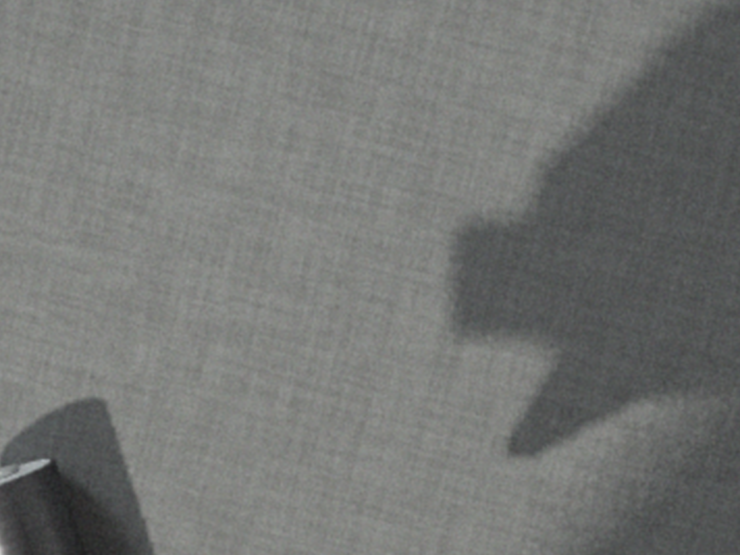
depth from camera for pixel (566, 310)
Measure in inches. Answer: 7.6
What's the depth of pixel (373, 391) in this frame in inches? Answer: 7.7
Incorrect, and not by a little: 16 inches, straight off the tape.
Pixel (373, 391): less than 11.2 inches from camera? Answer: no
